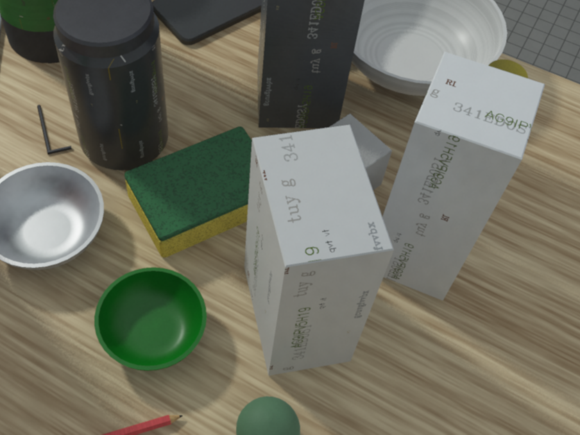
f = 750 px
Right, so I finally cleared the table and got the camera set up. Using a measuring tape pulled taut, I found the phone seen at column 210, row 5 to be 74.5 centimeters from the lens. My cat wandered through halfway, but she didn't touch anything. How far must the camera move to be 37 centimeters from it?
37.5 centimeters

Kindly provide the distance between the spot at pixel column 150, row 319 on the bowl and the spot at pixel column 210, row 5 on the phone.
33.8 centimeters

